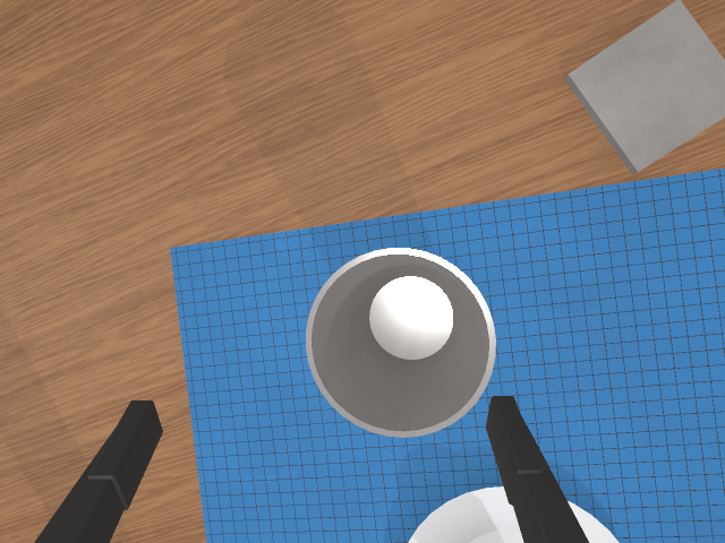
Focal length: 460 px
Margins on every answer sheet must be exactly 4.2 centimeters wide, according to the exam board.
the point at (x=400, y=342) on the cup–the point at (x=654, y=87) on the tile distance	22.8 centimeters
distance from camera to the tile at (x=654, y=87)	28.6 centimeters
